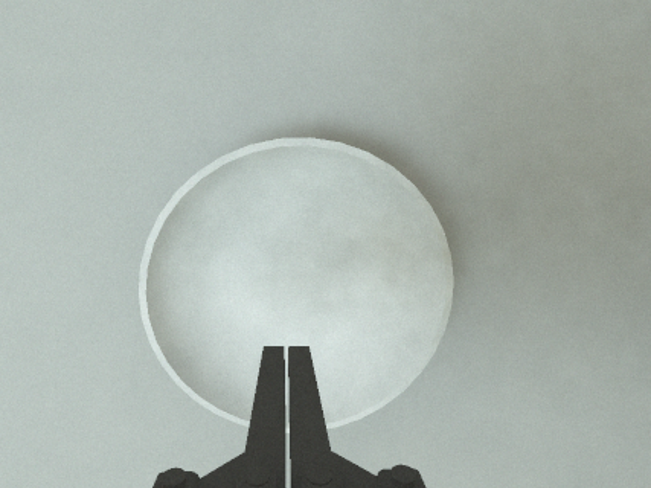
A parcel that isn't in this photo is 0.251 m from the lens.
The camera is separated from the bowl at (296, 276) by 0.228 m.
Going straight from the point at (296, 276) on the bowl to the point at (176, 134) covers 0.085 m.
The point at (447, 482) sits 0.276 m from the camera.
